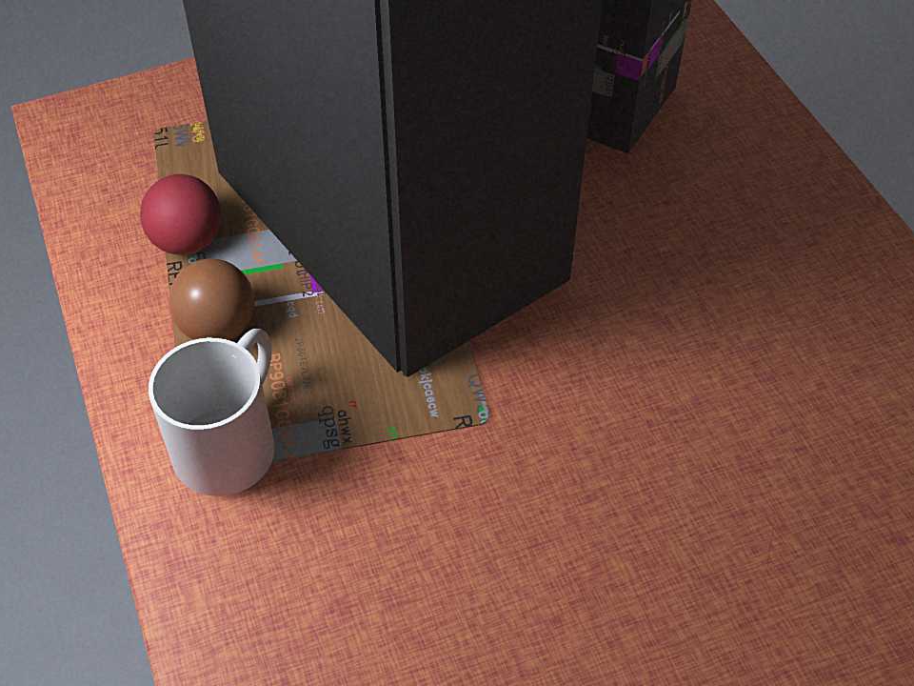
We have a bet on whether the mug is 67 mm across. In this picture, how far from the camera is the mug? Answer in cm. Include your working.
Actual span ~ 7.3 cm
Edge pixels: (159, 426), (265, 407)
Apparent span = sqrt((265 - 159)**2 + (426 - 407)**2) = 108 px
Focal length ~ 1230 px
Distance = focal length * actual span / apparent span = 1230 * 7.3 / 108 = 83.1 cm
